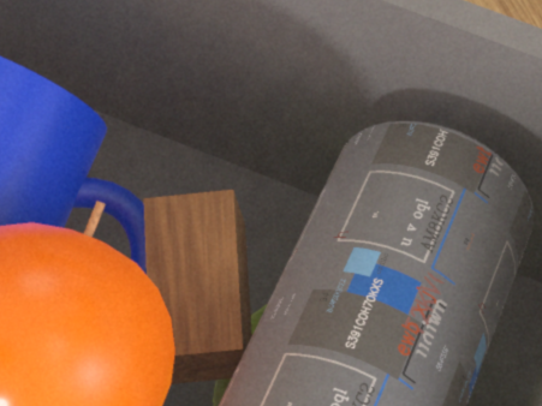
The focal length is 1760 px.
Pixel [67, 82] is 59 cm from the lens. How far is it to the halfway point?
It works out to 29.5 cm.

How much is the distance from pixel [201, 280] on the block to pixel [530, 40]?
I get 10.6 cm.

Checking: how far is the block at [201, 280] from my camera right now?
That's 46.4 cm.

